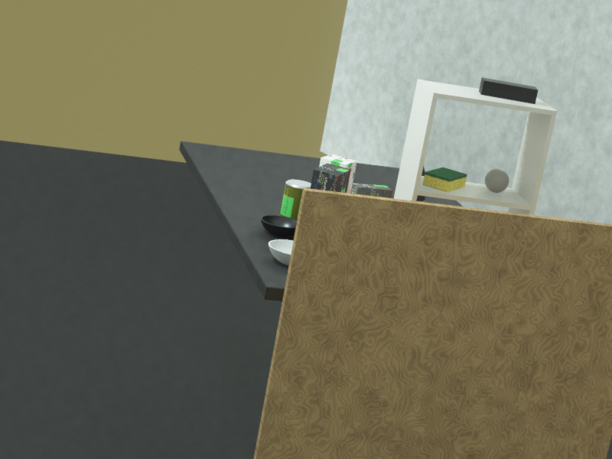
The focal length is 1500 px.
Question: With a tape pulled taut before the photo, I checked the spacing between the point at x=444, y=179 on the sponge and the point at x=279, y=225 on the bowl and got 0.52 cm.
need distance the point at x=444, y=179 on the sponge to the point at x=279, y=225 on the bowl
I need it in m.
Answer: I think there's been a mix-up: it looks like 0.52 meters, not 0.52 cm.

